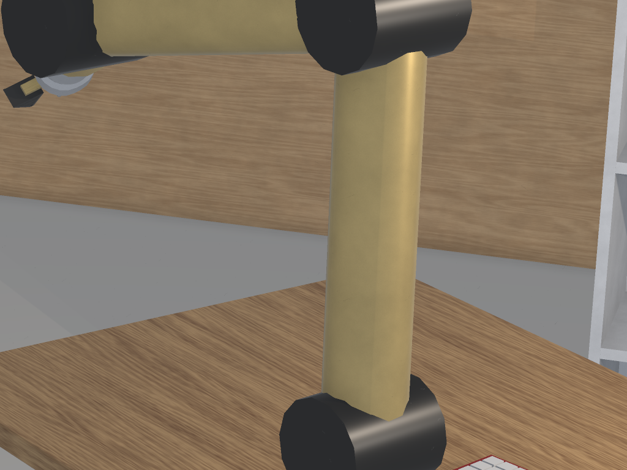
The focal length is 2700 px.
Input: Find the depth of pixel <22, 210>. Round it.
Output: 19 ft
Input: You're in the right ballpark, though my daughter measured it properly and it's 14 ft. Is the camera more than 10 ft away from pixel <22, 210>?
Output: yes
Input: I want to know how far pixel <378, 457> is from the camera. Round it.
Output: 6 ft
